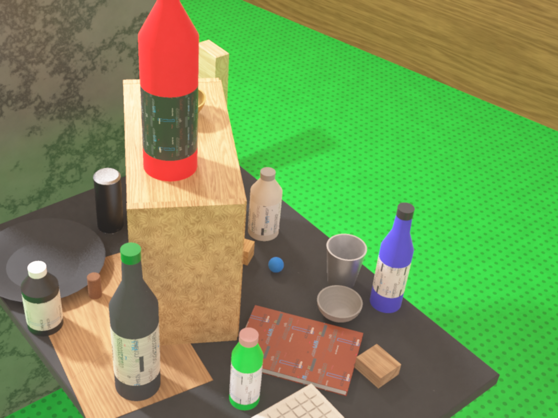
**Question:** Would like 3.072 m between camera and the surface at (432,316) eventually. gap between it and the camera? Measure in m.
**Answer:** The range from the camera to the surface at (432,316) is 2.627 m.

